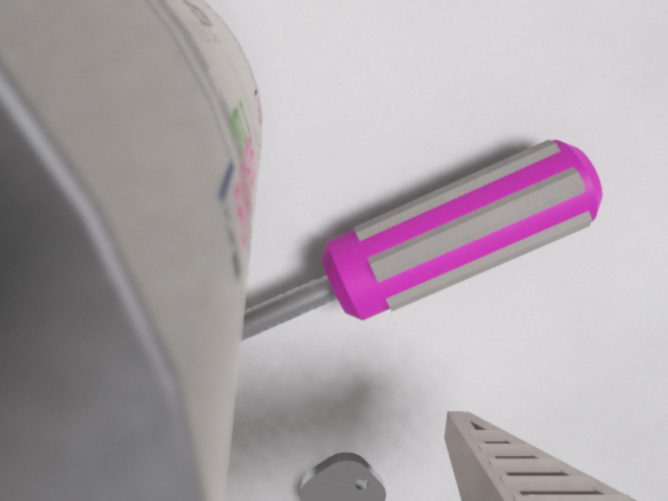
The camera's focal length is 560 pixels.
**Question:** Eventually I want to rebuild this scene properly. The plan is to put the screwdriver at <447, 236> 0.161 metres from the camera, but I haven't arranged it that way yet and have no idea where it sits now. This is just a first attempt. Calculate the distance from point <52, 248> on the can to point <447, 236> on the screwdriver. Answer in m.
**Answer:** 0.111 metres

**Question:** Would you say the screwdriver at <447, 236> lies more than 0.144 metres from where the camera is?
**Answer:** no

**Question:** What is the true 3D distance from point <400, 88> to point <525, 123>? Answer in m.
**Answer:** 0.032 metres

